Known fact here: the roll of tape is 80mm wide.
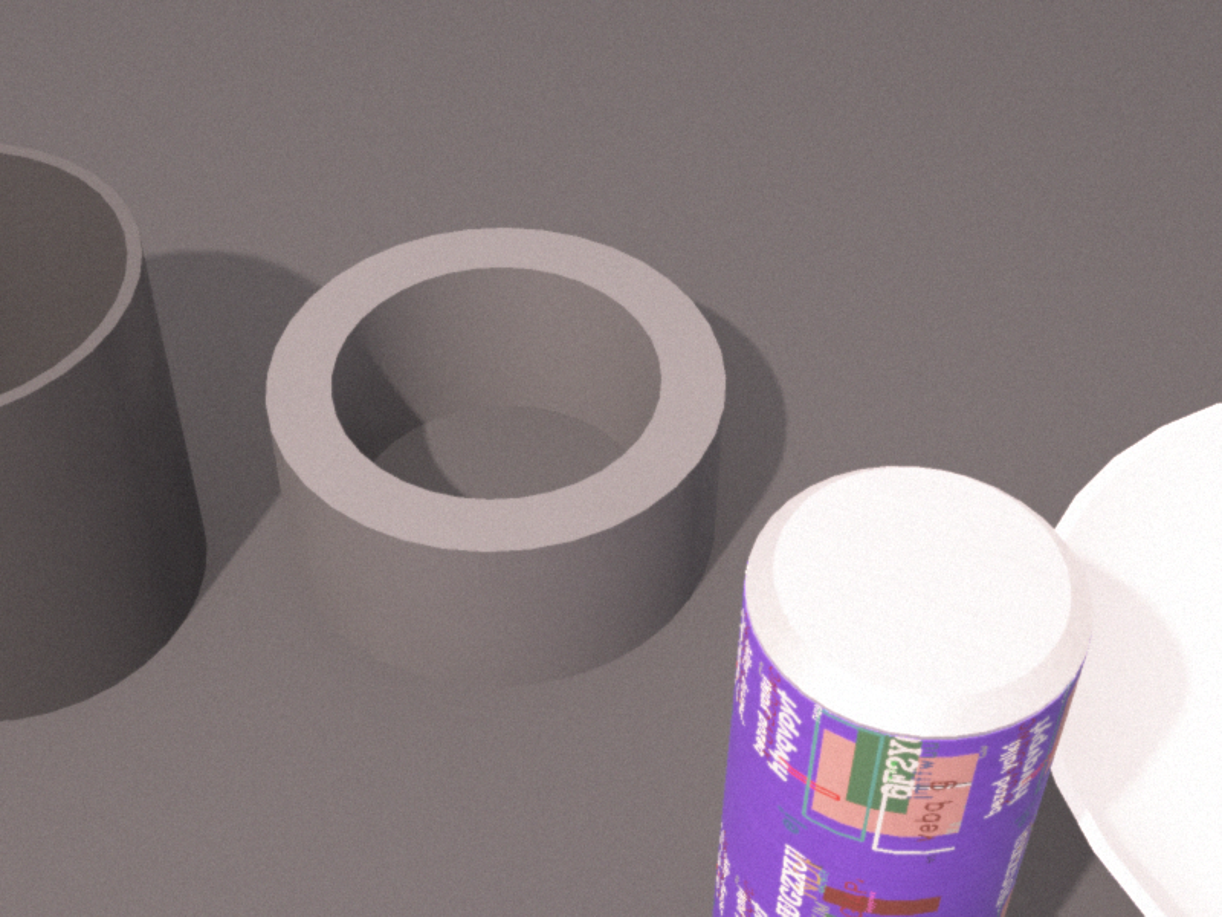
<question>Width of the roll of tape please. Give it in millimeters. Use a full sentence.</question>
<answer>The physical width of the roll of tape comes out to 80mm.</answer>
